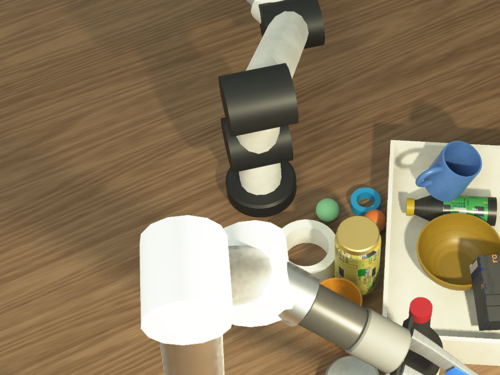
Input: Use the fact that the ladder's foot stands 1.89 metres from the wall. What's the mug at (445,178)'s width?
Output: 0.07 metres
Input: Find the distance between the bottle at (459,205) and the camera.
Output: 1.76 metres
